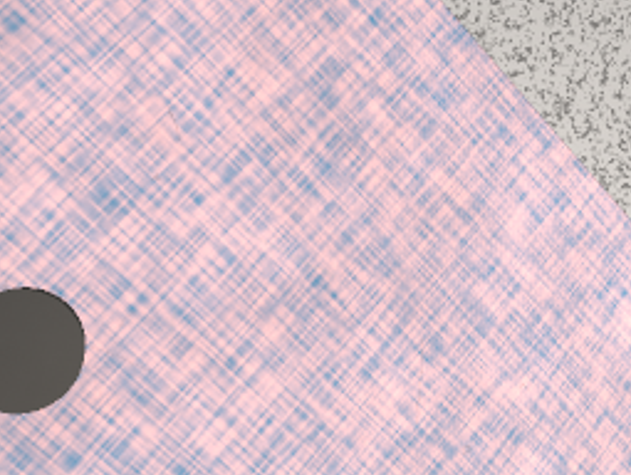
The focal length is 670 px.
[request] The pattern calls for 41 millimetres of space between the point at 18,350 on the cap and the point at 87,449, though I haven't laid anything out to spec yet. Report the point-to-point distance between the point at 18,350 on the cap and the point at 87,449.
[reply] 43 millimetres
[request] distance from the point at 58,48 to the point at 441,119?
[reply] 141 millimetres
